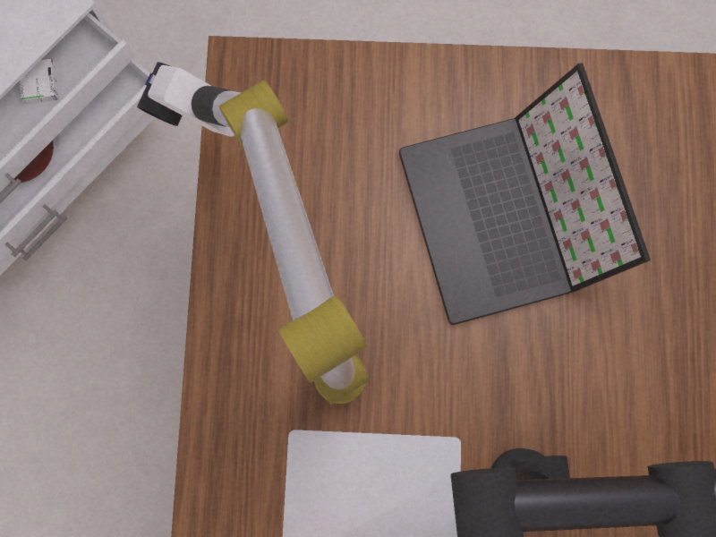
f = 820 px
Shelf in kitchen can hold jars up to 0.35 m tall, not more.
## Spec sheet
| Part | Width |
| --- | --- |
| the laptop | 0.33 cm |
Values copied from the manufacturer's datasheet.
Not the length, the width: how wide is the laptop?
It looks closer to 0.33 m, so I'd double-check that 0.33 cm.
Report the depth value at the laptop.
The laptop sits about 1.36 m away.
